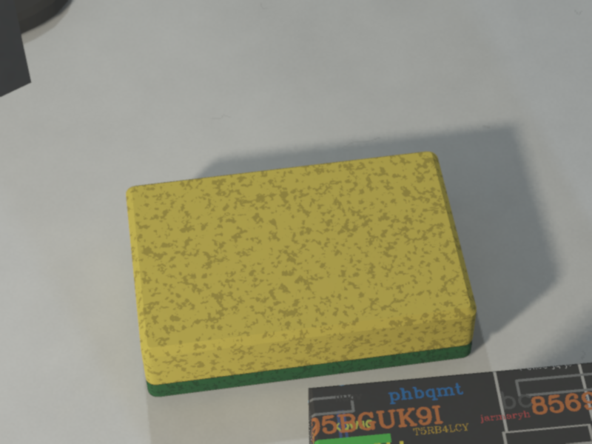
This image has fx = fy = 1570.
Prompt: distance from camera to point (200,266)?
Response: 45.5 cm

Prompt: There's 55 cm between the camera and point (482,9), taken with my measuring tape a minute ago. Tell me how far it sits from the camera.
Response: 55 cm

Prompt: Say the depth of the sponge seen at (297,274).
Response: 45.2 cm

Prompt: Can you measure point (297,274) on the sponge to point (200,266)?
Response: 2.8 cm

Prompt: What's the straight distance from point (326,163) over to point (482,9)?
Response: 10.8 cm

